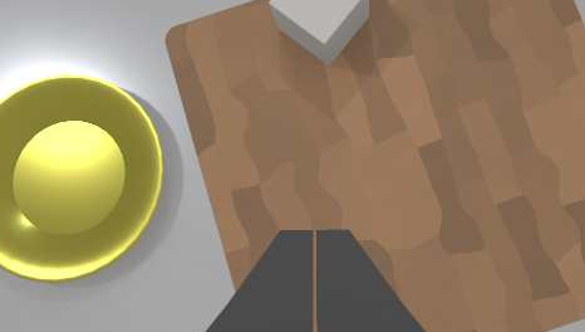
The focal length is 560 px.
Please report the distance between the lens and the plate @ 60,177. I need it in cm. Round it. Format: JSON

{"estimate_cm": 45}

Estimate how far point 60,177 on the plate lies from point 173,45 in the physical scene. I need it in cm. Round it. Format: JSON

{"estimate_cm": 13}

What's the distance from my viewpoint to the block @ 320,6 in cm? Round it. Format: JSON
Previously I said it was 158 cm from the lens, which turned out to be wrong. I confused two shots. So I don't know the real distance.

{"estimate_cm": 39}

